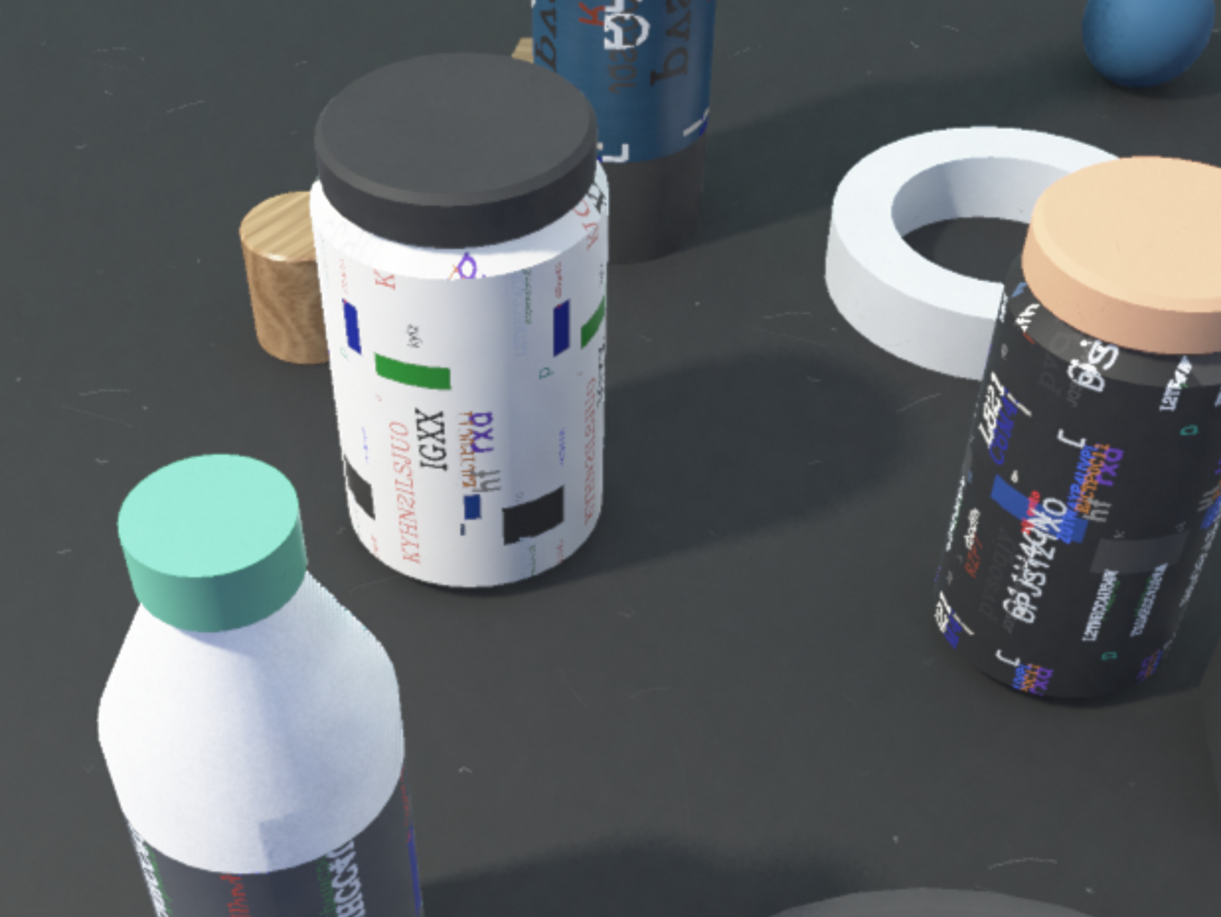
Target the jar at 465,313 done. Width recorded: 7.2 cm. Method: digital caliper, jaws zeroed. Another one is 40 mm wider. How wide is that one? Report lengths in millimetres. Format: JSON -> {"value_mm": 112}
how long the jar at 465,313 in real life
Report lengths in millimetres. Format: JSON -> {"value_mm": 141}
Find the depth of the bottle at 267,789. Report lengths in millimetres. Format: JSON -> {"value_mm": 296}
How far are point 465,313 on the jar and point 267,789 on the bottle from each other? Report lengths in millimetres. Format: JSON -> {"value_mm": 161}
